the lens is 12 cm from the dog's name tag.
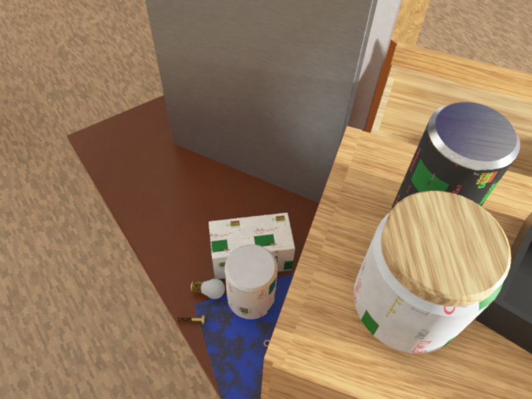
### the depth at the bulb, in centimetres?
The z-distance from the camera to the bulb is 74.7 cm.

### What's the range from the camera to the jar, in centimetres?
The jar is at a depth of 30.8 cm.

